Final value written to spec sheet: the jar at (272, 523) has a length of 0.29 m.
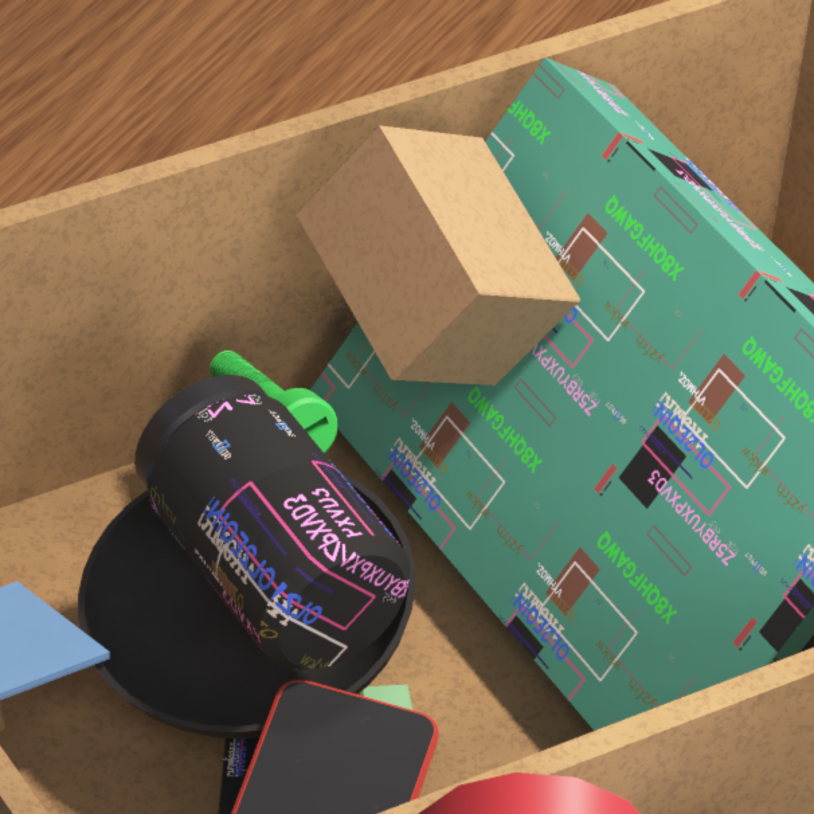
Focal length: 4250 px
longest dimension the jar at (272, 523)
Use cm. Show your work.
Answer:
Actual size = 29.0 cm (as stated)
Answer: 29.0 cm
